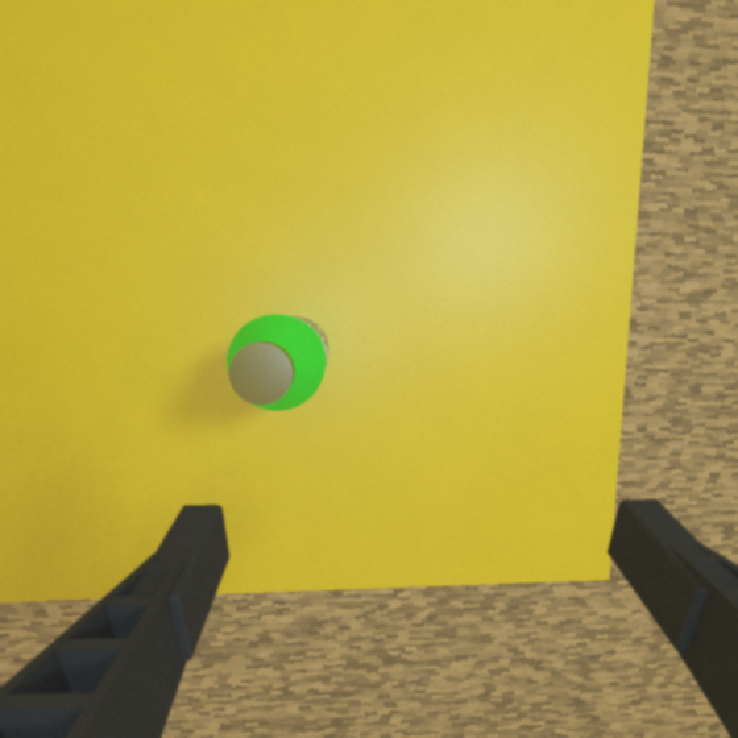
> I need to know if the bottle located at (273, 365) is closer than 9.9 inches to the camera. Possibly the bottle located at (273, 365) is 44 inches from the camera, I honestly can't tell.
Yes
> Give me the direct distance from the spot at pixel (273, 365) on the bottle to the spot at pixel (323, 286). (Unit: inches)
7.3 inches
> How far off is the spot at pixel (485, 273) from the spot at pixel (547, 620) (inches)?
48.1 inches
